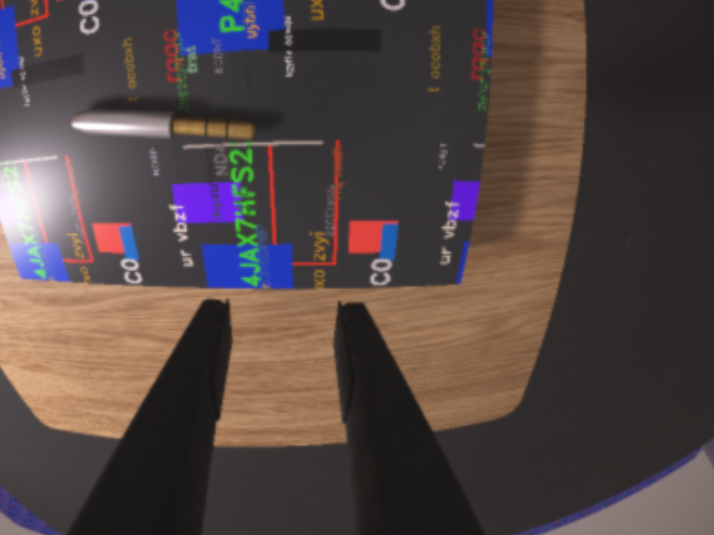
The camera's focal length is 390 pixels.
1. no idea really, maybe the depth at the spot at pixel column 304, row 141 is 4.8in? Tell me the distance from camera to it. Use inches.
5.4in.
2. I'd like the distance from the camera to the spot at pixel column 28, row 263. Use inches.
5.8in.
